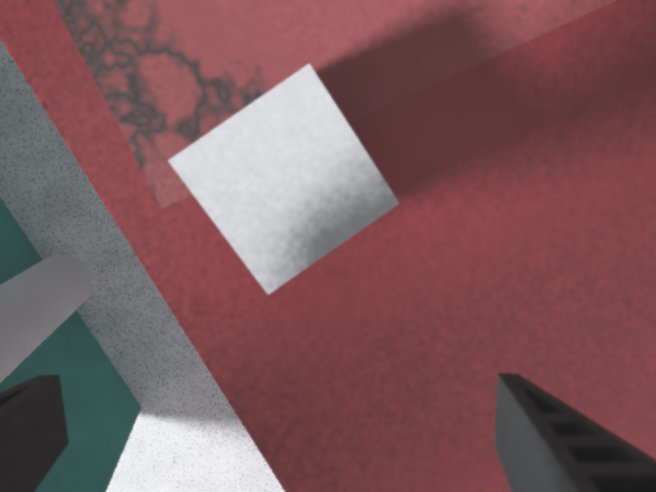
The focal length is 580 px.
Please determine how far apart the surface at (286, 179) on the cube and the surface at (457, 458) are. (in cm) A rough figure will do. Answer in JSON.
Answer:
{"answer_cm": 15}
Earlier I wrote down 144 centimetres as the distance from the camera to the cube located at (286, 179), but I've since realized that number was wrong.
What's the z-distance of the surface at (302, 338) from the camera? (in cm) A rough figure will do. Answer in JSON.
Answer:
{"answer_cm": 23}
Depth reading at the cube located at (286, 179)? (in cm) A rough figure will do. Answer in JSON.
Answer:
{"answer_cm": 17}
